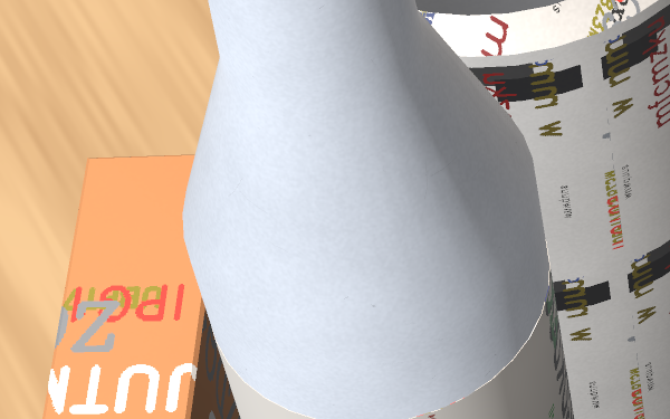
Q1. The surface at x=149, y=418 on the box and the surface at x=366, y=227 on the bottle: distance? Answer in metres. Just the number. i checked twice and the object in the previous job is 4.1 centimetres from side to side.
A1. 0.099

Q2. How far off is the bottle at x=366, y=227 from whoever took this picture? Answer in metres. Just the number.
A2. 0.44

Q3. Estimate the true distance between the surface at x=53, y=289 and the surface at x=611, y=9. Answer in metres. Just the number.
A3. 0.199

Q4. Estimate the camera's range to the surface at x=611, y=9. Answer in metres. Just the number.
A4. 0.491

